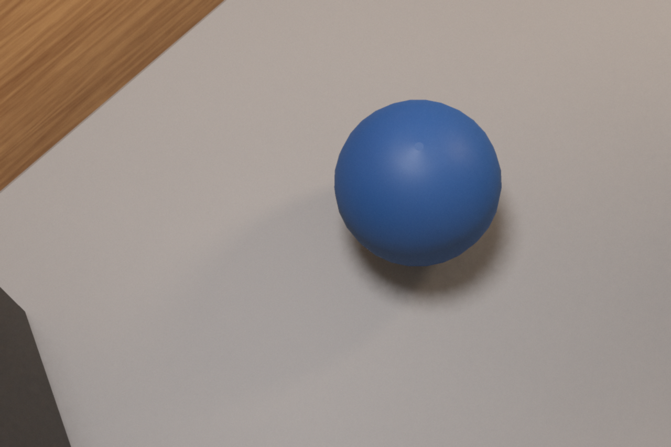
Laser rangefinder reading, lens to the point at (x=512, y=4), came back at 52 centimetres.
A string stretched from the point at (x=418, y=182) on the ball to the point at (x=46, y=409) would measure 16.8 centimetres.
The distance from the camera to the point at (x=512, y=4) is 52 centimetres.
